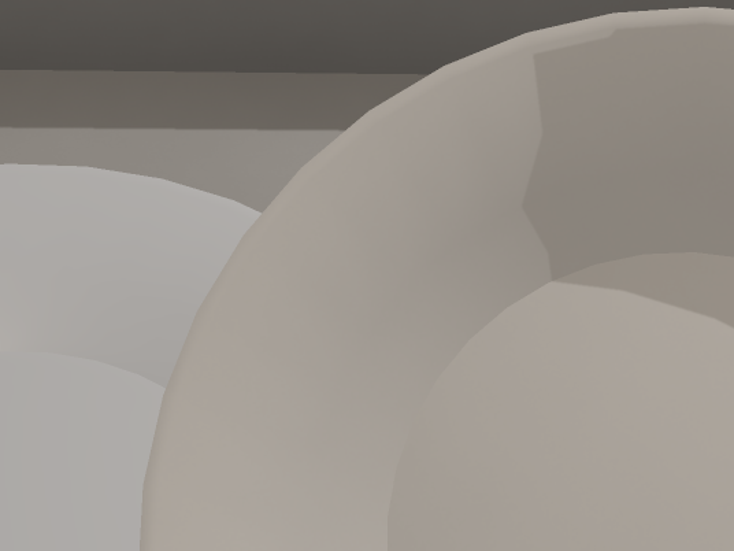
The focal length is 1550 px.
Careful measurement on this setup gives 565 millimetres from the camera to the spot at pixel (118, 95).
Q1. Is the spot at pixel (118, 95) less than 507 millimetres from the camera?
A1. No.

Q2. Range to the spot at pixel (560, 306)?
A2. The camera is 397 millimetres from the spot at pixel (560, 306).

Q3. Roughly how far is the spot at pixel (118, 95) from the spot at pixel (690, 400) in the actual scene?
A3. I get 267 millimetres.

